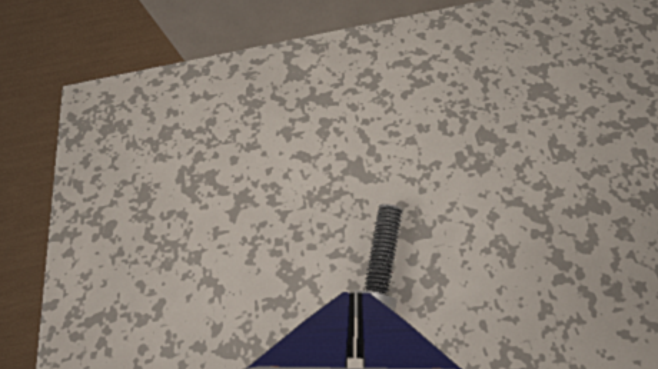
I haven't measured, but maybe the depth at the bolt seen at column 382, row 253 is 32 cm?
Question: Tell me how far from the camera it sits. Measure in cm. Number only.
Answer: 24.7

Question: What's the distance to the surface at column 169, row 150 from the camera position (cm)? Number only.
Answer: 32.6

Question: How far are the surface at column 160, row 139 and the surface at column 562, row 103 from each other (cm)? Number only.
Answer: 36.2

